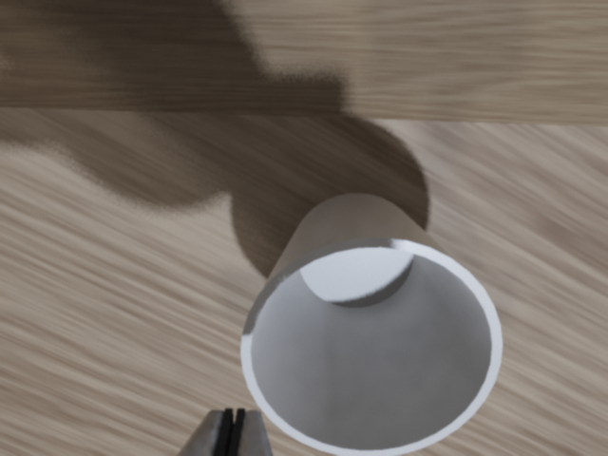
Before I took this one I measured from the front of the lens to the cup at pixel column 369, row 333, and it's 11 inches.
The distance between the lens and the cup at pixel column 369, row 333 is 11 inches.
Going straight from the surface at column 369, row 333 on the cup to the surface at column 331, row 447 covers 3 inches.
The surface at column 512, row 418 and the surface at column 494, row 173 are 6 inches apart.
